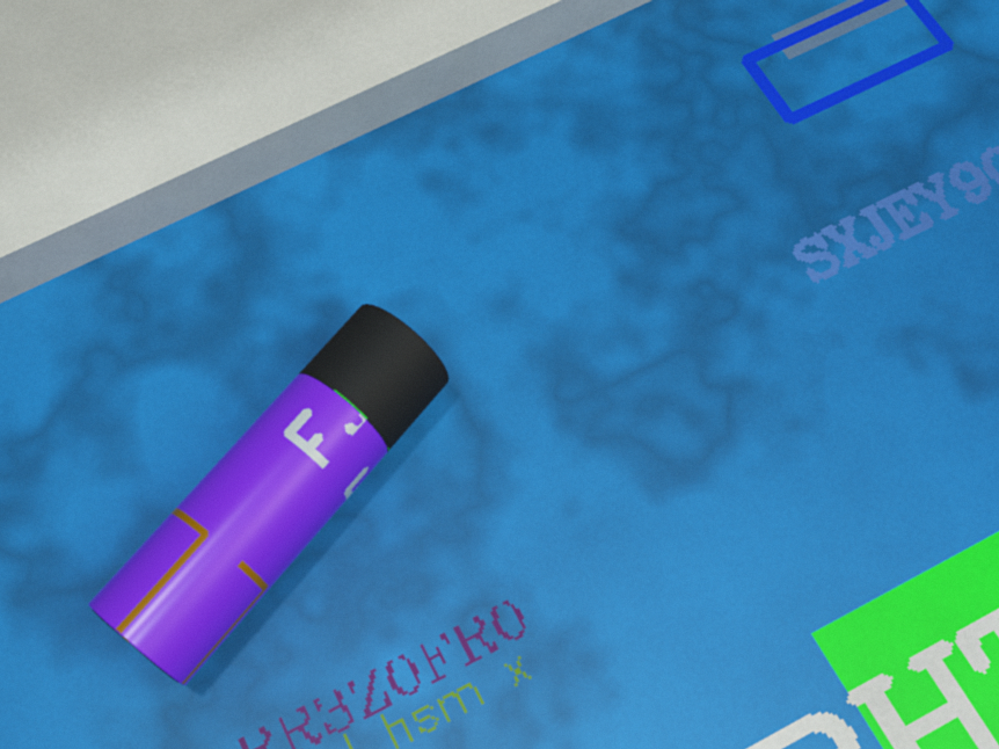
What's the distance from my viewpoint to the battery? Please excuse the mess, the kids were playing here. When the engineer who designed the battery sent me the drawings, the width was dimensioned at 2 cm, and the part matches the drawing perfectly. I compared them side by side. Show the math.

Actual size = 2.0 cm, as given
Endpoints: (229, 450), (319, 529)
Size in the image = √((319 − 229)² + (529 − 450)²) = 120 px
Focal length ≈ 1220 px
Distance = focal length × actual size ÷ size in the image = 1220 × 2.0 ÷ 120 = 20.3 cm
